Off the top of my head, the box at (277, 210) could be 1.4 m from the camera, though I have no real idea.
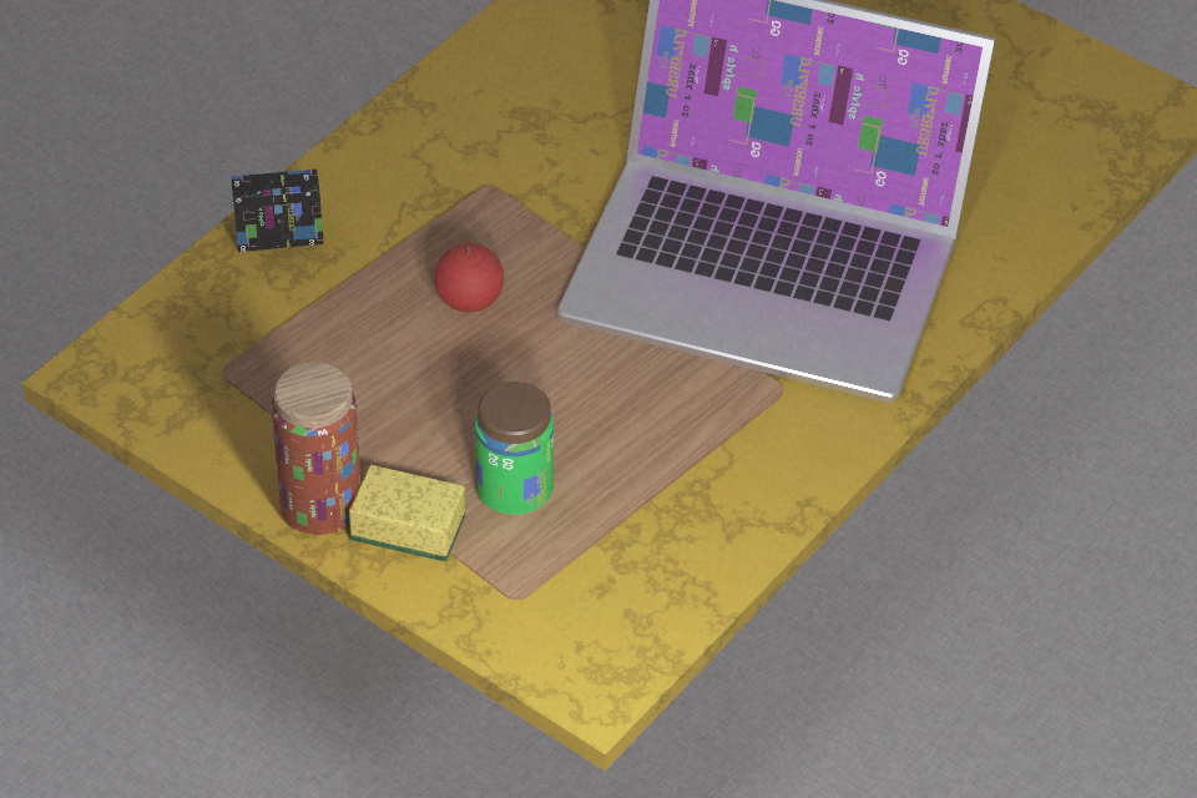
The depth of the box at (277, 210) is 3 m.
